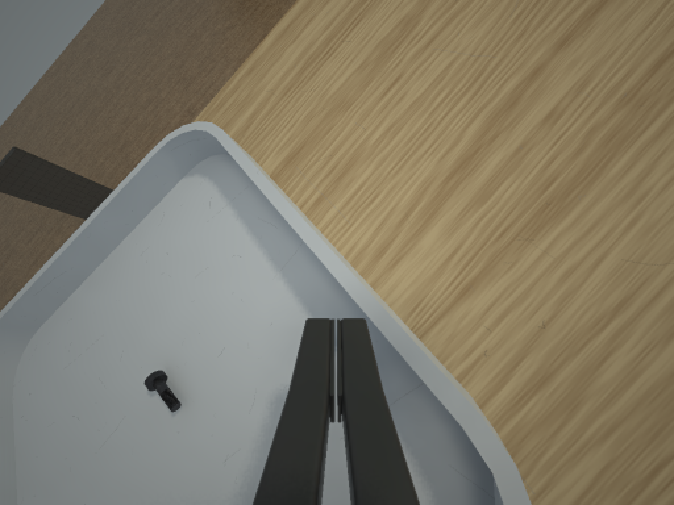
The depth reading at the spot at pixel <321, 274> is 151 millimeters.
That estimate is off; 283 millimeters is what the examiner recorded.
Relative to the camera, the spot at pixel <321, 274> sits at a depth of 283 millimeters.
